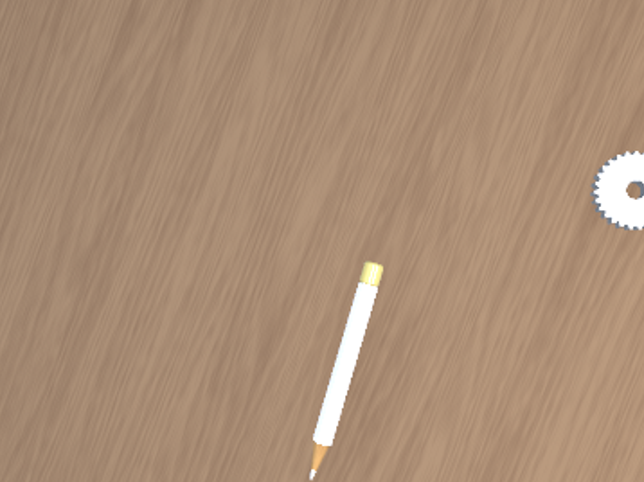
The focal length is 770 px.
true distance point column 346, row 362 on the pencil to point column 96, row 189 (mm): 172
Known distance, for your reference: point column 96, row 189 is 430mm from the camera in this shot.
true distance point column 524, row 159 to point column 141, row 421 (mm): 250
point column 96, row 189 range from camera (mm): 430
